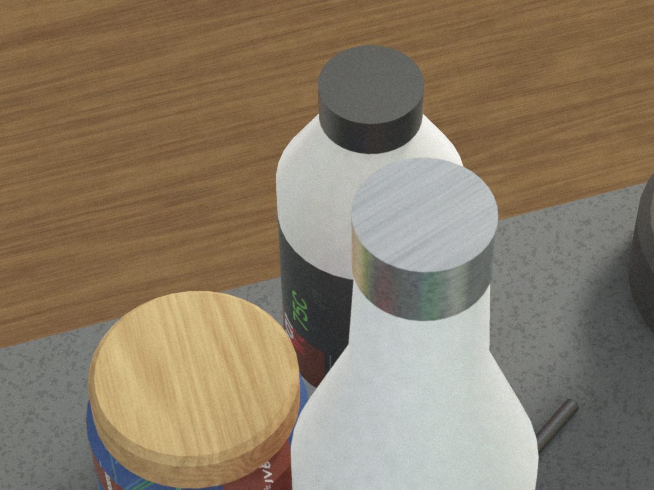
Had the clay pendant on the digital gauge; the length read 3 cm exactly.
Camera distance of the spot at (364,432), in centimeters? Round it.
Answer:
43
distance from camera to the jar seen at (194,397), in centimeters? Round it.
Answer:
51
